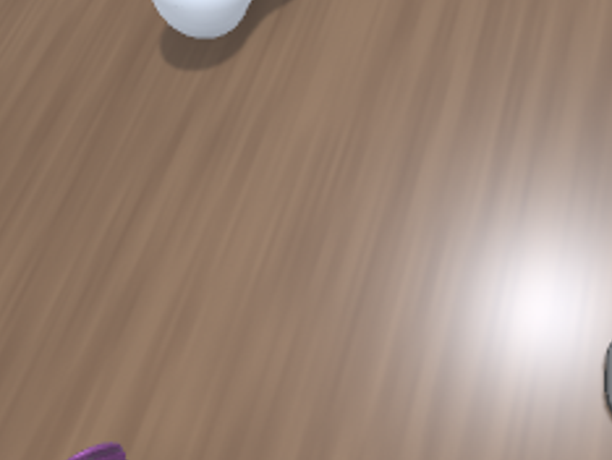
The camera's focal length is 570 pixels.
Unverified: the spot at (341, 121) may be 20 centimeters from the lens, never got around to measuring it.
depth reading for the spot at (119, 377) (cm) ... 16
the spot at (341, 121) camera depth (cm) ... 18
